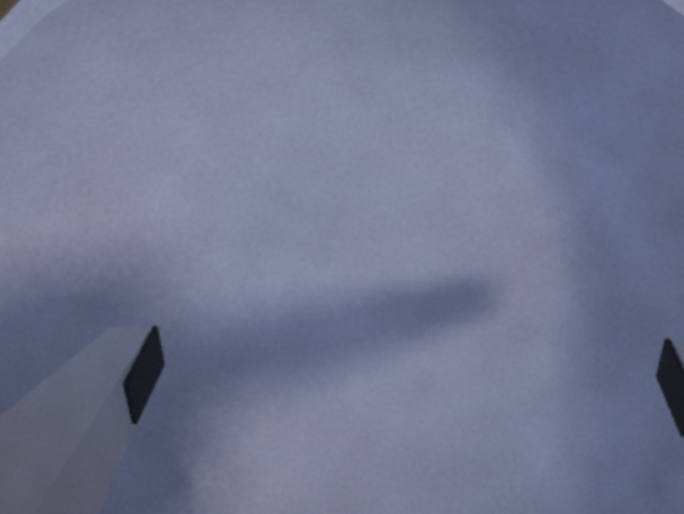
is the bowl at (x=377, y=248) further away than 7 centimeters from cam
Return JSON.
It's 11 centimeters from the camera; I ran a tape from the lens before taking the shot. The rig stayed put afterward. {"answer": true}
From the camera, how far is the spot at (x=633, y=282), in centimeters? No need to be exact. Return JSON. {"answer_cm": 11}
